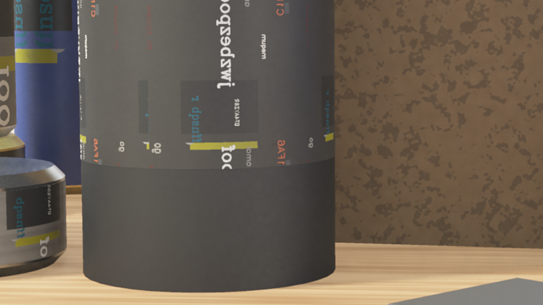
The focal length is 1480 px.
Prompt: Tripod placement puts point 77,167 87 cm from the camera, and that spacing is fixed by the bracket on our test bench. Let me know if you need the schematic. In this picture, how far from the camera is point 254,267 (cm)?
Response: approximately 56.9 centimetres

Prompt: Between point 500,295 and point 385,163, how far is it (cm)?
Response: approximately 27.1 centimetres

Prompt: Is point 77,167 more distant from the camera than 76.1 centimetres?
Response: yes

